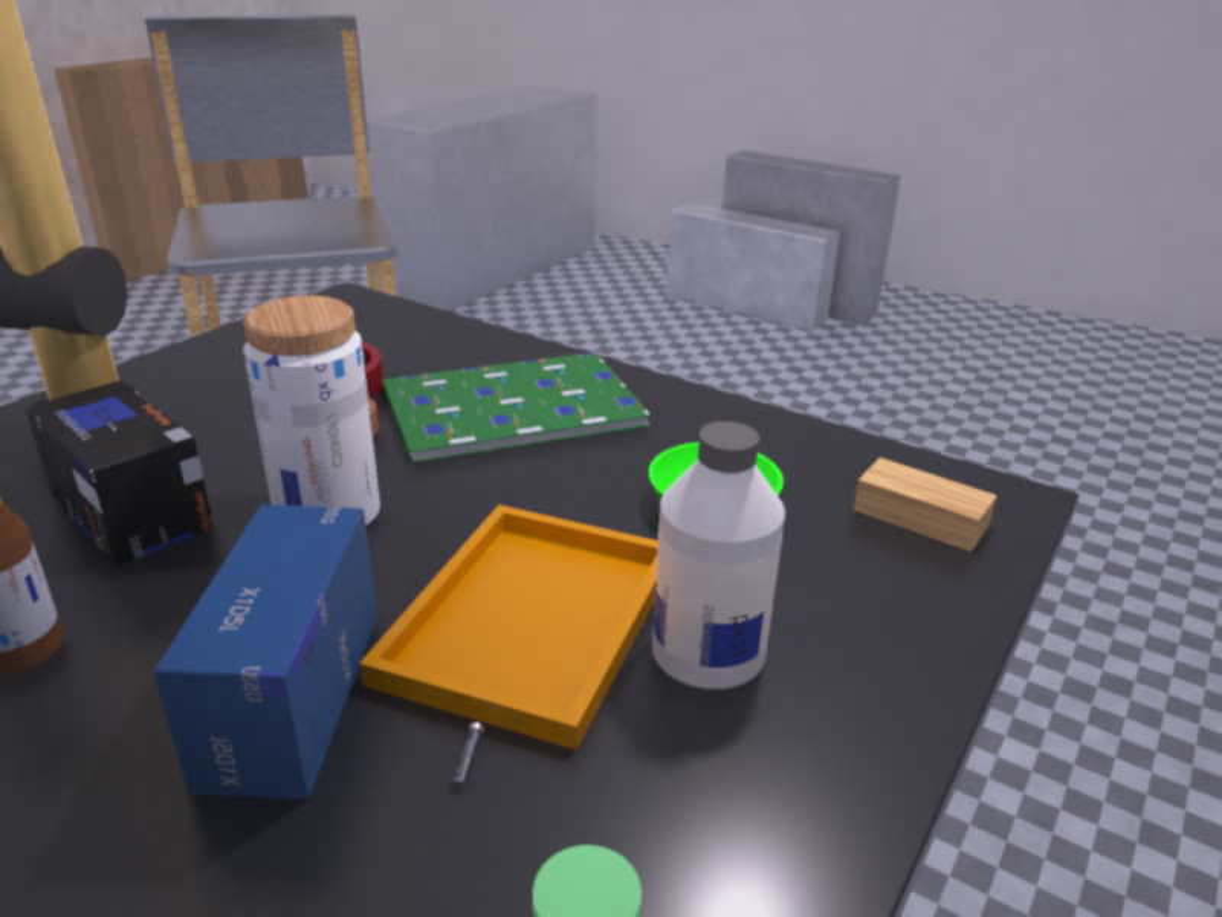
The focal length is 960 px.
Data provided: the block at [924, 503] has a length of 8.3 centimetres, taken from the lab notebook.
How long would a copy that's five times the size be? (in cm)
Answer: That would be 41.5 centimetres.
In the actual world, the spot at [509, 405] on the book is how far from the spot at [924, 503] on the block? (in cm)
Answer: 31.6 centimetres
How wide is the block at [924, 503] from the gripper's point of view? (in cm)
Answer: 4 centimetres wide.
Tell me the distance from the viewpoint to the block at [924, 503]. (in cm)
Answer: The camera is 60.8 centimetres from the block at [924, 503].
